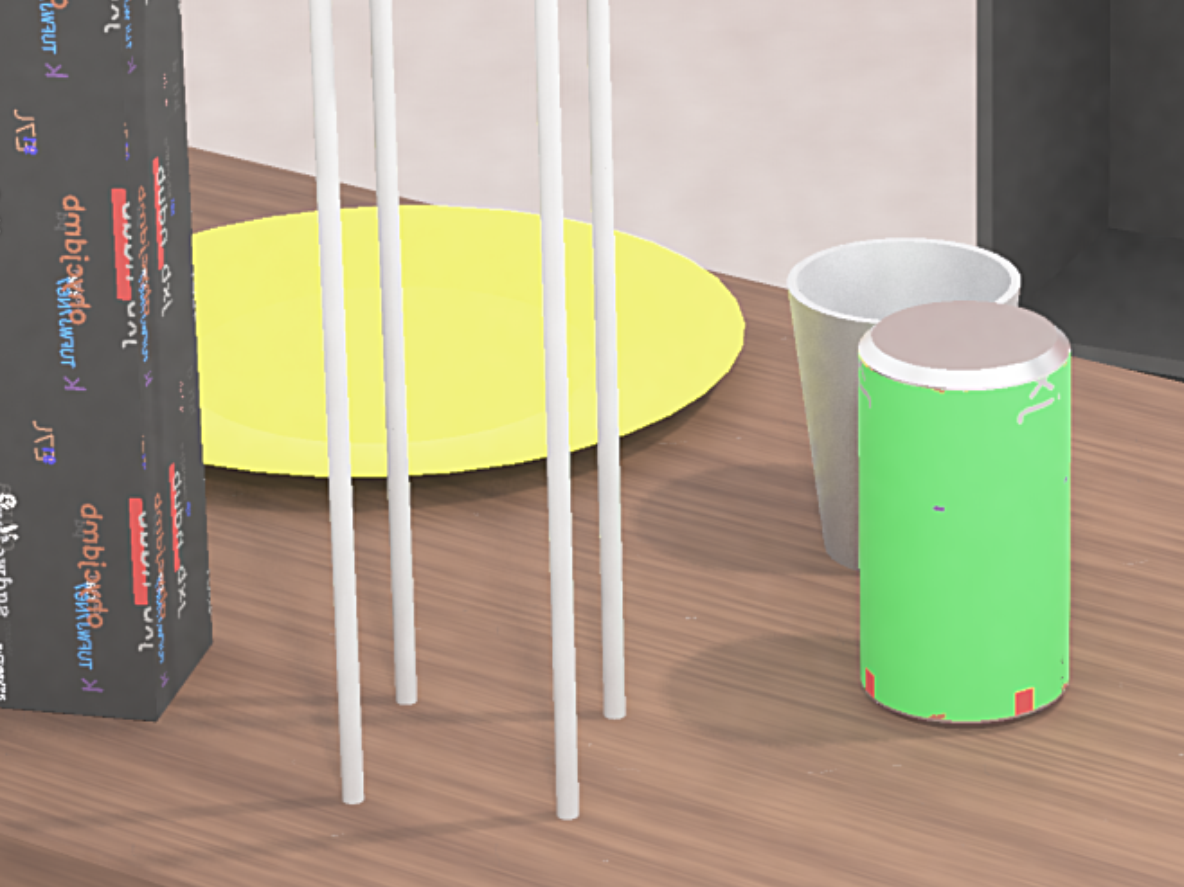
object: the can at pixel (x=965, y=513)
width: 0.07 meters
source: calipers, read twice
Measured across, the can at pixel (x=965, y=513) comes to 0.07 meters.
